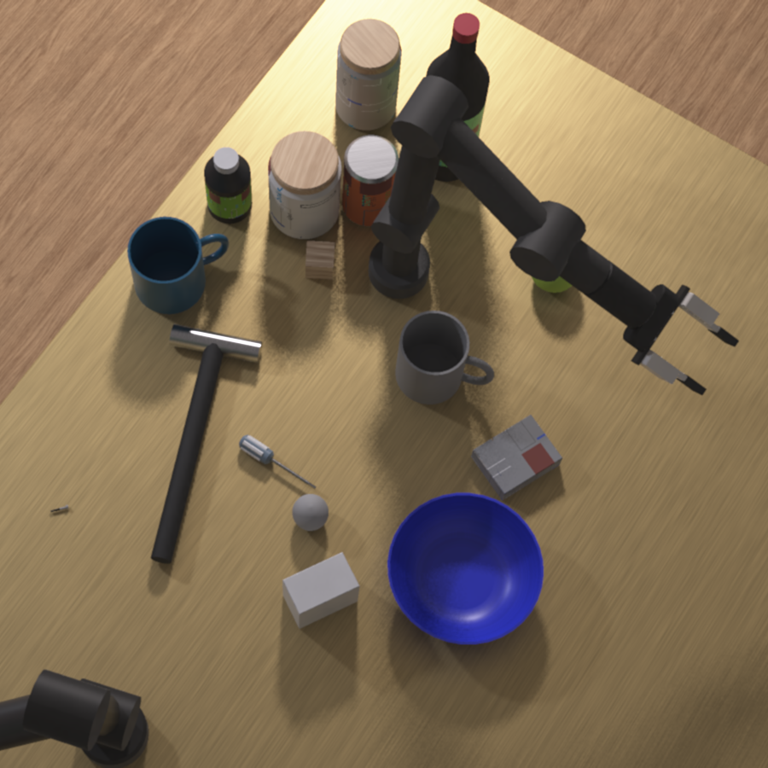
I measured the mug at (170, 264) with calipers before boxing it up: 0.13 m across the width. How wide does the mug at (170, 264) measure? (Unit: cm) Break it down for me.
Real span = 13.0 cm (as stated)
So the width is 13.0 cm.
